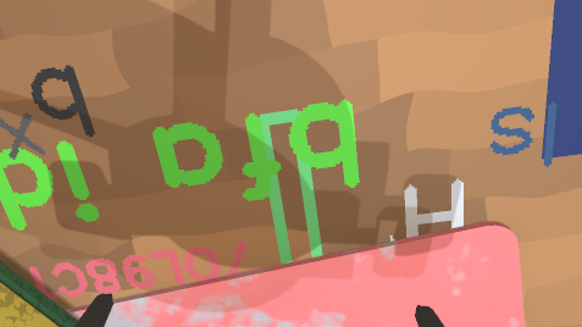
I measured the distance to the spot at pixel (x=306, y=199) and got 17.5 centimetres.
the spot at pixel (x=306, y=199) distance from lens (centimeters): 17.5
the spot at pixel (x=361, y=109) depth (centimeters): 16
